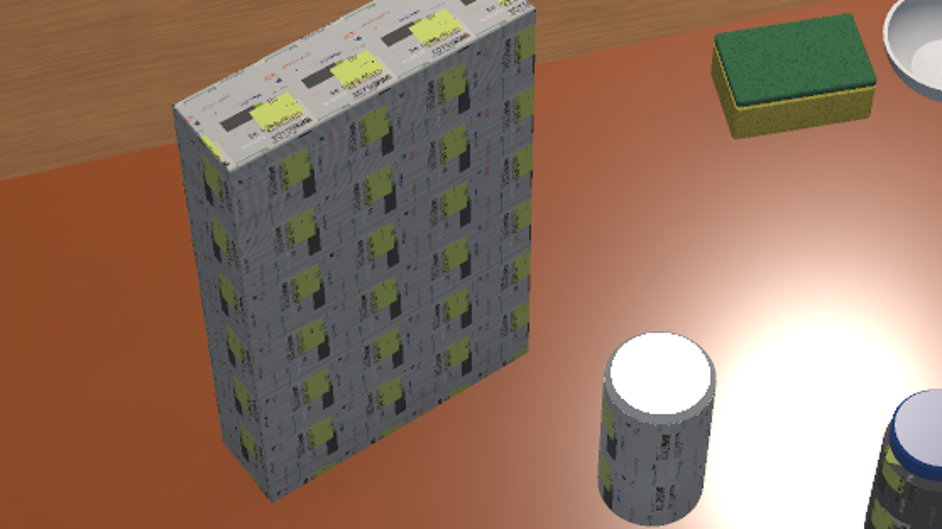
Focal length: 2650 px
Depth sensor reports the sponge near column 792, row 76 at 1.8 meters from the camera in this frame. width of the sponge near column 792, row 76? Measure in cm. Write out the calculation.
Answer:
Distance from the camera = 180.0 cm (as stated)
Edges: (785, 24), (801, 128)
Size in the image = √((801 − 785)² + (128 − 24)²) = 105 px
Real size = distance from the camera × size in the image ÷ focal length = 180.0 × 105 ÷ 2650 = 7.1 cm
